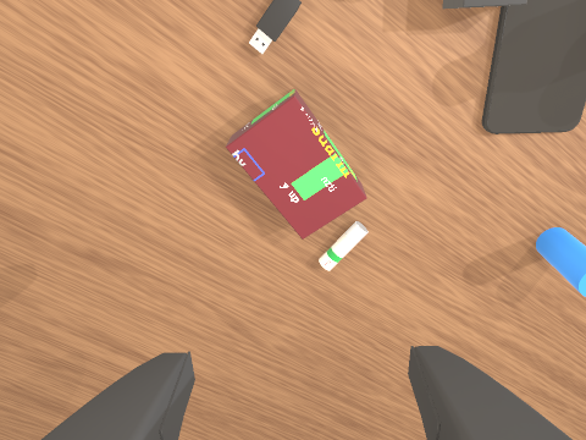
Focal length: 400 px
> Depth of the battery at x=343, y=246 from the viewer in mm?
348 mm.
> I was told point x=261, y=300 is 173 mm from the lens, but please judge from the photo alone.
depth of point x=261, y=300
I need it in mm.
392 mm.
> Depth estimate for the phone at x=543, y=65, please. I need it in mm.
285 mm.
